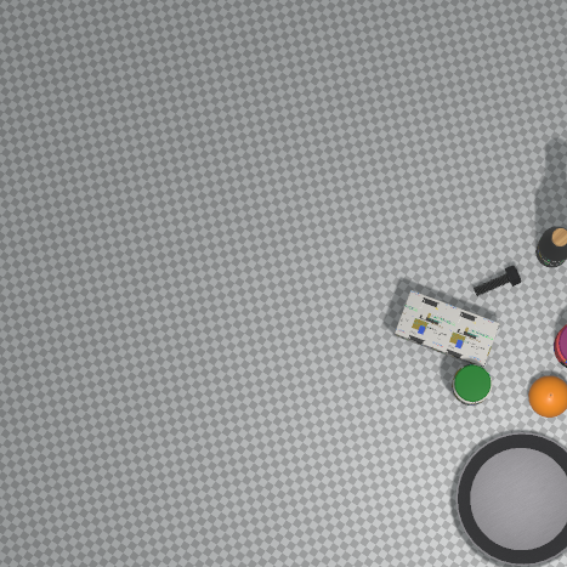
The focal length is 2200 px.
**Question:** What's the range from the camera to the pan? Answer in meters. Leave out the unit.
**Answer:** 4.02

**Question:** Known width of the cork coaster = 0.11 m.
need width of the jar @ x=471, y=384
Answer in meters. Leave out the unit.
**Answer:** 0.07

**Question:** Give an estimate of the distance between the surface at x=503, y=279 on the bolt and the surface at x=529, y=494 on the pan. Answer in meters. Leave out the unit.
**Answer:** 0.4

